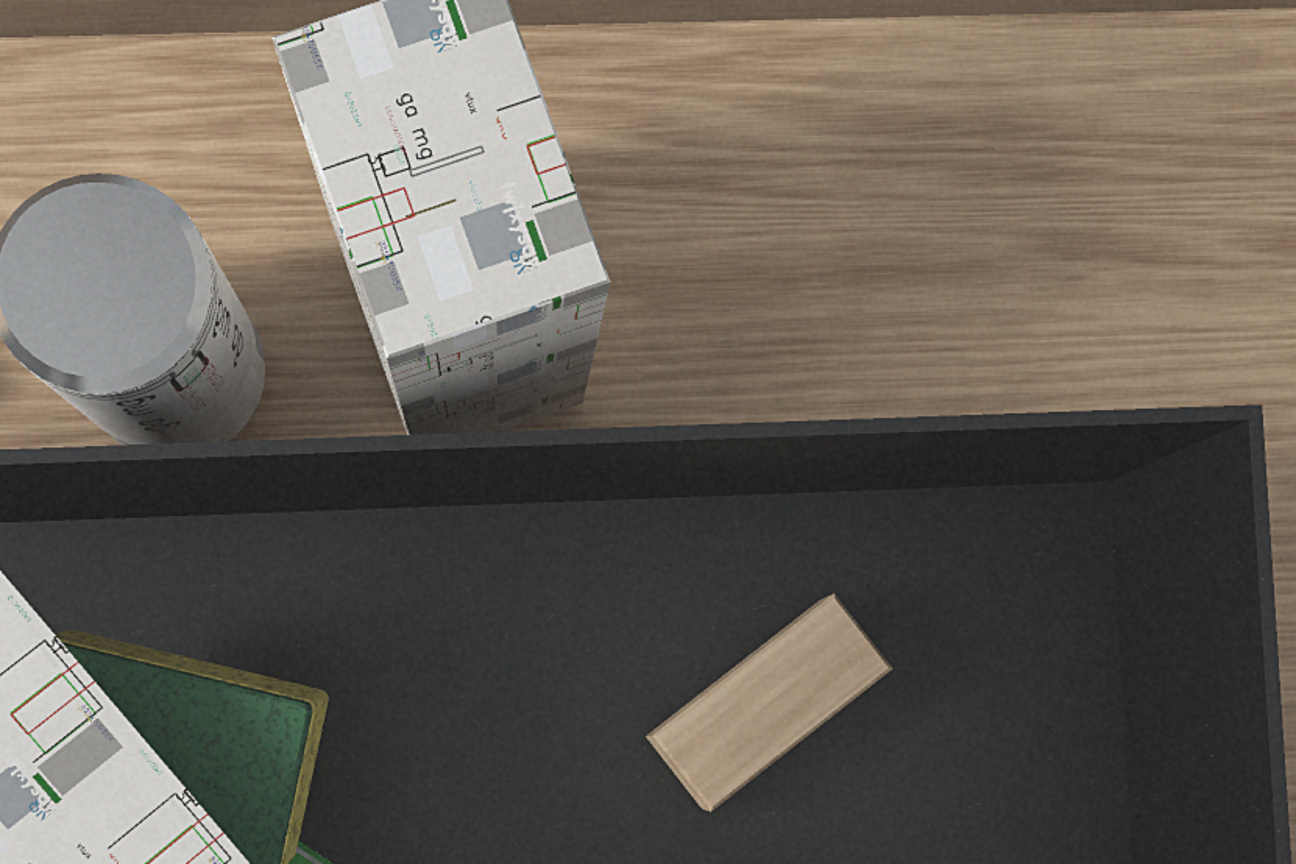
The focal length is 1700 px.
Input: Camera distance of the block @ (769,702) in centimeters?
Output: ~59 cm
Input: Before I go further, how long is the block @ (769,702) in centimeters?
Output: ~8 cm
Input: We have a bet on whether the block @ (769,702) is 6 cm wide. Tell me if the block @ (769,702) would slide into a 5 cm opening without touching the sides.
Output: Yes
